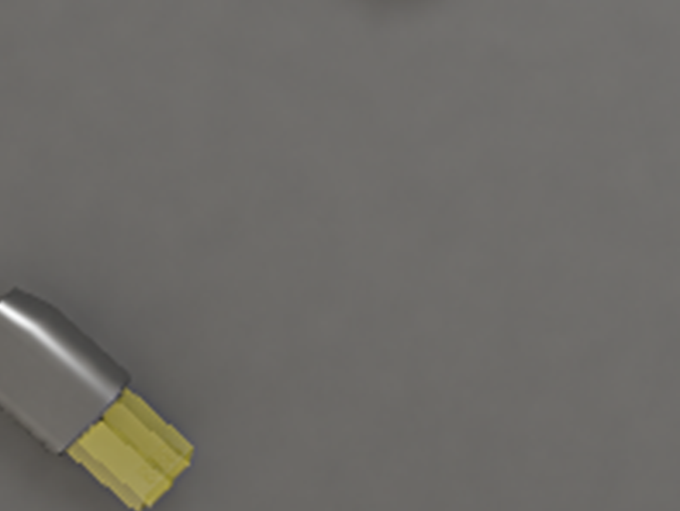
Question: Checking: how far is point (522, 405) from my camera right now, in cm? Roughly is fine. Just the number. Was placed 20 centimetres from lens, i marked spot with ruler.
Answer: 20

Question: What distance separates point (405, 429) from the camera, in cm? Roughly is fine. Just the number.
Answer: 20

